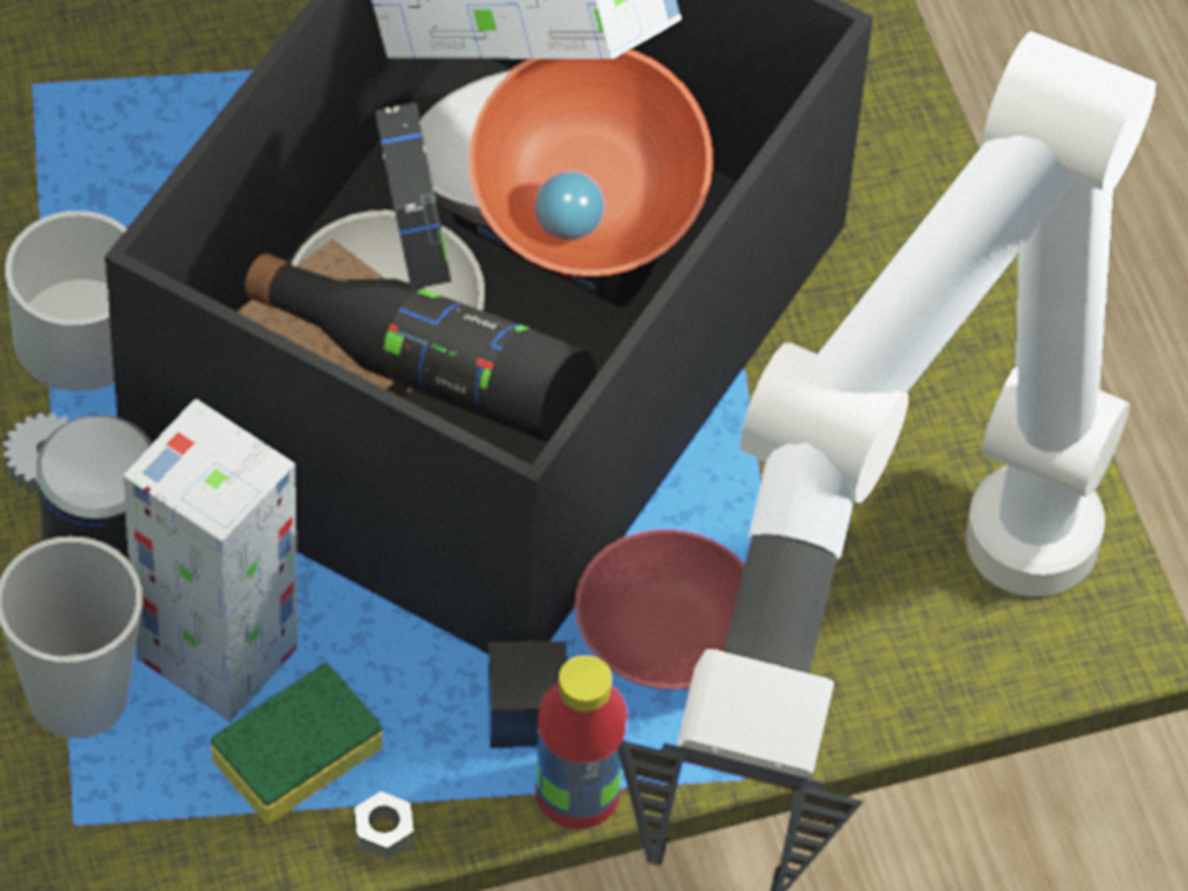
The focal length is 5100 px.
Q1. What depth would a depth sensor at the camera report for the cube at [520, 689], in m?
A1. ~3.08 meters

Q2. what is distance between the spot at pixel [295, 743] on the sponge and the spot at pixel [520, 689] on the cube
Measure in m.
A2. ~0.14 meters

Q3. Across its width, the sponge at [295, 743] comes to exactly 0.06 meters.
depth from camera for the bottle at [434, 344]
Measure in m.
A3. ~2.87 meters

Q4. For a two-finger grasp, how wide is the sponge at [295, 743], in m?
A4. 0.06 meters

